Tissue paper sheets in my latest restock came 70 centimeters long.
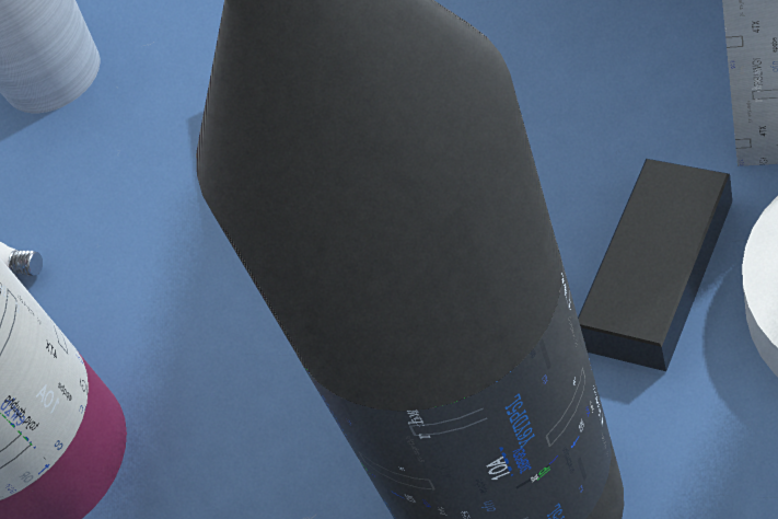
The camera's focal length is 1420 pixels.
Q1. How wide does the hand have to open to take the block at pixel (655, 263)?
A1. 4.1 centimeters

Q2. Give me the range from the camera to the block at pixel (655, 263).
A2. 58.7 centimeters

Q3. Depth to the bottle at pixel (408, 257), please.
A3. 35.8 centimeters

